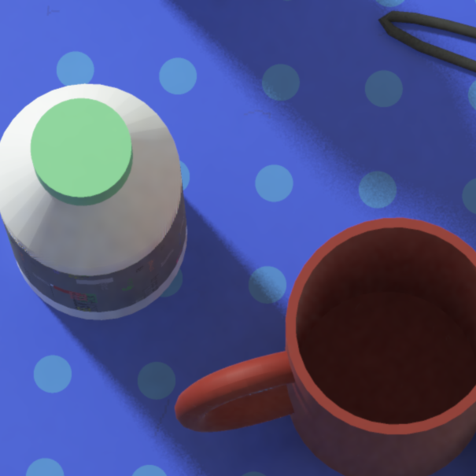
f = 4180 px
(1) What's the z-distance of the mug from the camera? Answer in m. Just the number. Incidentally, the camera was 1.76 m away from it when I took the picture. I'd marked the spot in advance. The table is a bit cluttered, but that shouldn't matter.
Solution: 1.76
